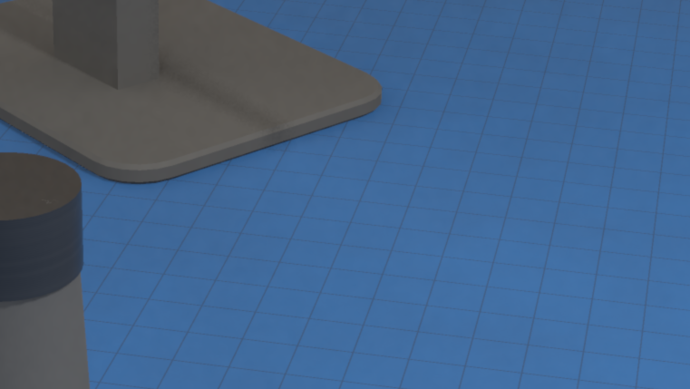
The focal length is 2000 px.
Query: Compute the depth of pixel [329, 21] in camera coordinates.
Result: 1111 mm
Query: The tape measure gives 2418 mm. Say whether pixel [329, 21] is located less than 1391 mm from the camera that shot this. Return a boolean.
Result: false
